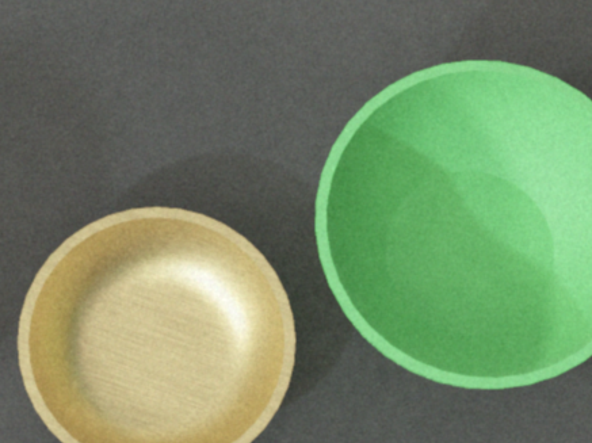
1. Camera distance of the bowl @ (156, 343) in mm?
around 717 mm
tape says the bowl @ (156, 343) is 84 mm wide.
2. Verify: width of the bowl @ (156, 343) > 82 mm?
yes
